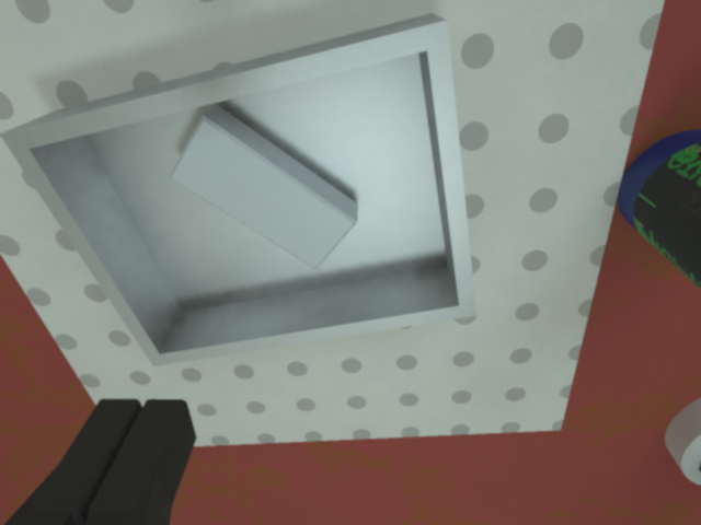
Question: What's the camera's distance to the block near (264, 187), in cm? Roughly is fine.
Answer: 18 centimeters

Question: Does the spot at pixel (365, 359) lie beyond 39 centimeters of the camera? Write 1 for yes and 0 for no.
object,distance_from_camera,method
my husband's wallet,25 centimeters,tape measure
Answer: 0

